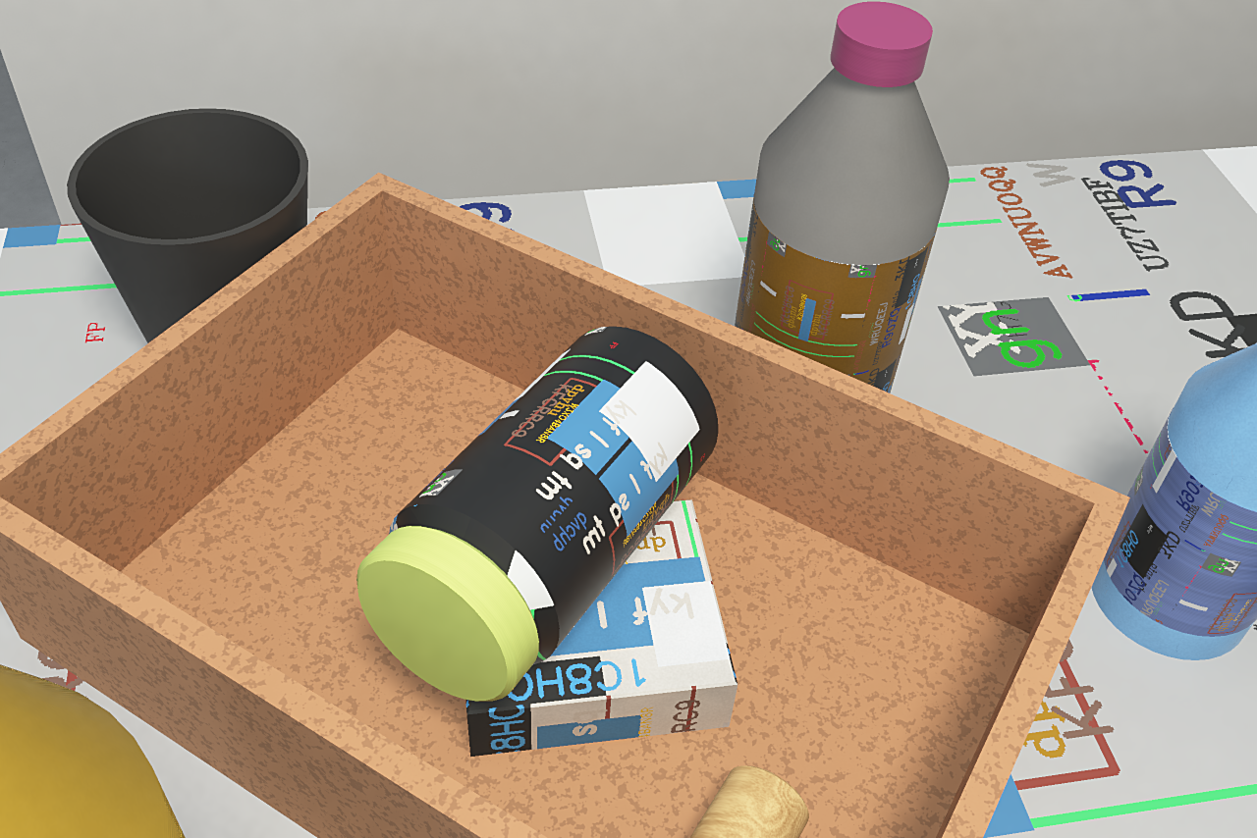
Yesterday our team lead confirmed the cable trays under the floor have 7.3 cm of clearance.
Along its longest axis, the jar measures 13.2 cm.
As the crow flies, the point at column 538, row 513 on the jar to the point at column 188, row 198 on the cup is 24.8 cm.
